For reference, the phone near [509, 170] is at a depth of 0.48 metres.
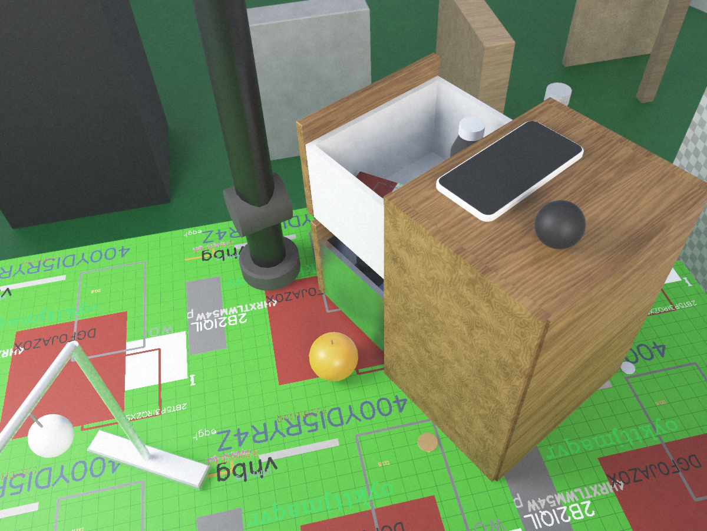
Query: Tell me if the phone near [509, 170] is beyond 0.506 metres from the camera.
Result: No.
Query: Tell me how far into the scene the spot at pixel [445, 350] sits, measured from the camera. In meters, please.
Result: 0.524 metres.
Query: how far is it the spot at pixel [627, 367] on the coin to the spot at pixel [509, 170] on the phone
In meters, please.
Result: 0.301 metres.
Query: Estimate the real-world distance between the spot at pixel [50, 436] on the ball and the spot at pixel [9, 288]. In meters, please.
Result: 0.386 metres.
